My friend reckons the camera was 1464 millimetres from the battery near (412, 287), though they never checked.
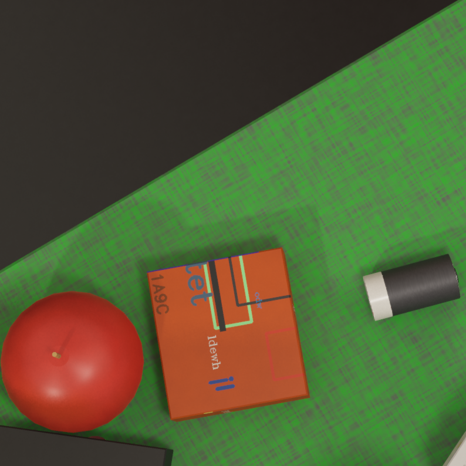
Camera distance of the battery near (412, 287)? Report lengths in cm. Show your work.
Real size ≈ 2.5 cm
Edge pixels: (406, 264), (418, 308)
Size in pixels = √((418 − 406)² + (308 − 264)²) = 46 px
Focal length ≈ 1510 px
Distance = focal length × real size ÷ size in pixels = 1510 × 2.5 ÷ 46 = 82.1 cm
